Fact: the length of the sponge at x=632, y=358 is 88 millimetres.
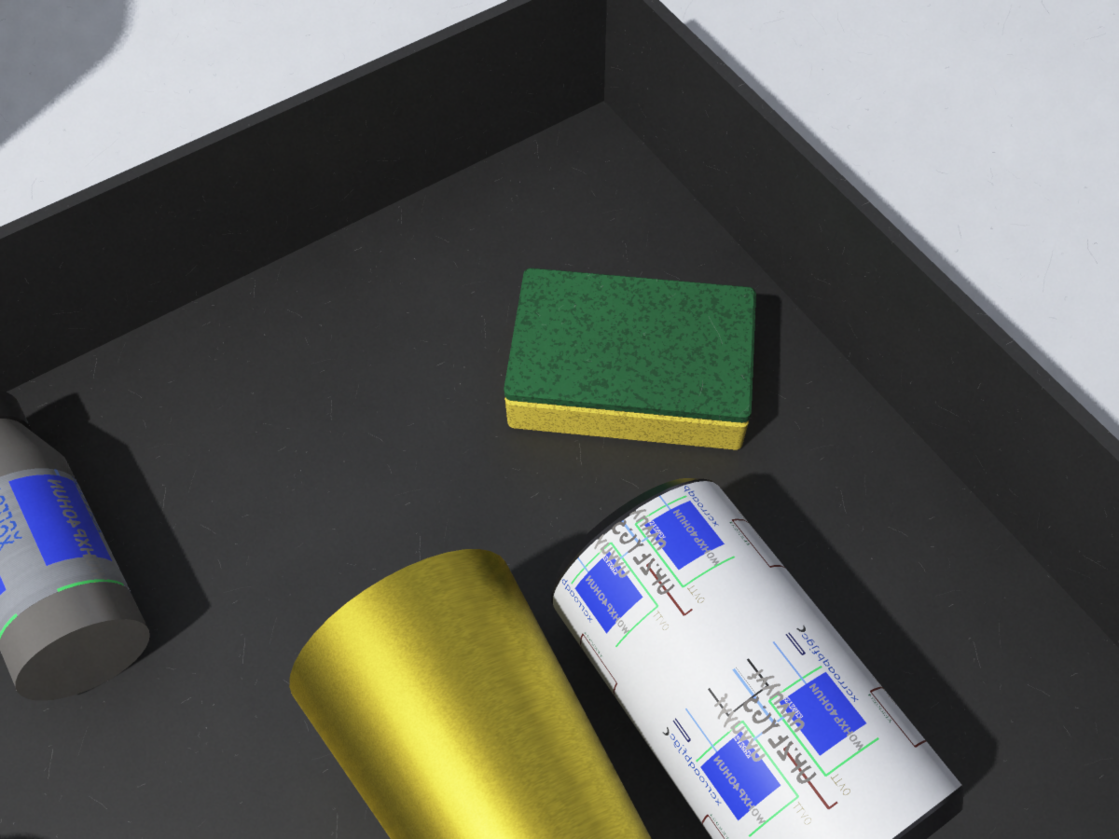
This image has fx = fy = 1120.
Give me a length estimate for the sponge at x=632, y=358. 88 millimetres.
